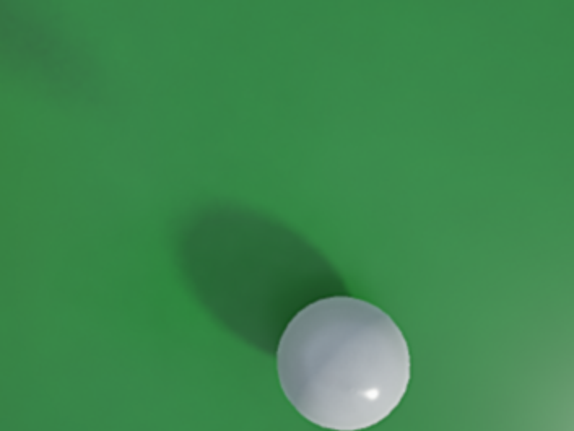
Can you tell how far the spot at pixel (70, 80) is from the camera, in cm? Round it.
around 17 centimeters

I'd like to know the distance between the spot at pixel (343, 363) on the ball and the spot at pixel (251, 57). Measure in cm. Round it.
around 8 centimeters

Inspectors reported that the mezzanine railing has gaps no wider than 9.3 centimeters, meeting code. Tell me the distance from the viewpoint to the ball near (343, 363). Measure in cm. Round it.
around 15 centimeters

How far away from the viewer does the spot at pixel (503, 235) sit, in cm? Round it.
around 18 centimeters

